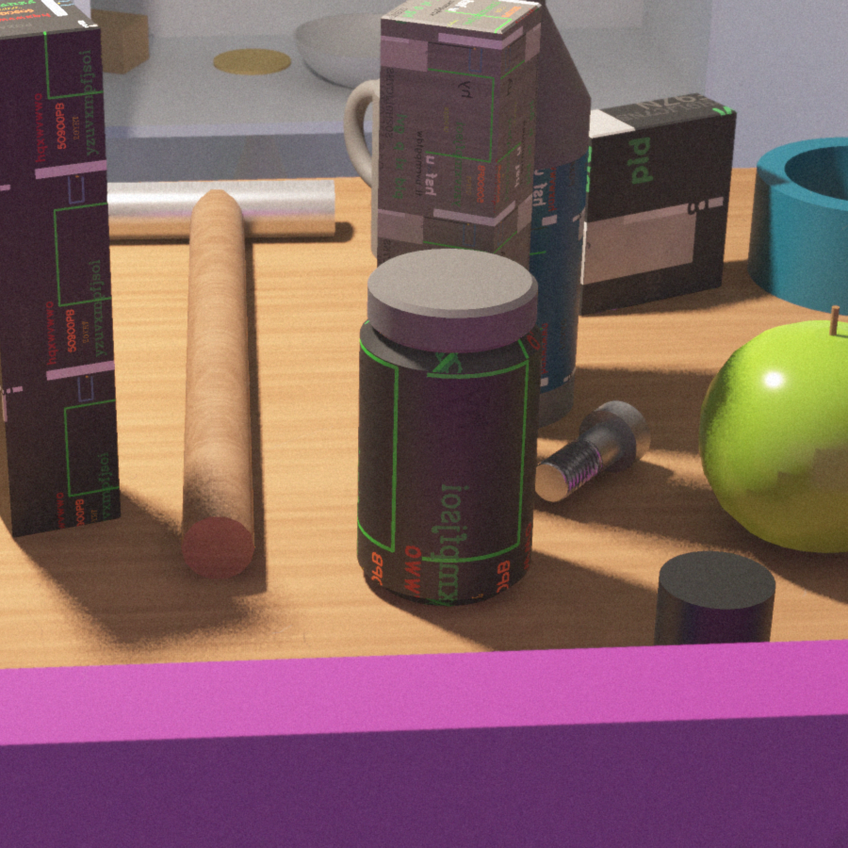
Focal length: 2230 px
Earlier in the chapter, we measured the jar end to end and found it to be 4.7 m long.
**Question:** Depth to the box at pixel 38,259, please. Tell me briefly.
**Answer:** 29.6 in, roughly.

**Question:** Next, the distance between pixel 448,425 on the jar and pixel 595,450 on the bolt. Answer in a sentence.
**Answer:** They're about 4.7 in apart.

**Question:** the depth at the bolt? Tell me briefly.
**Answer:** Looks like 32.1 in.

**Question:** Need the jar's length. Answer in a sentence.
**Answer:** That 4.7 m doesn't fit this picture. I'd estimate 4.7 in.

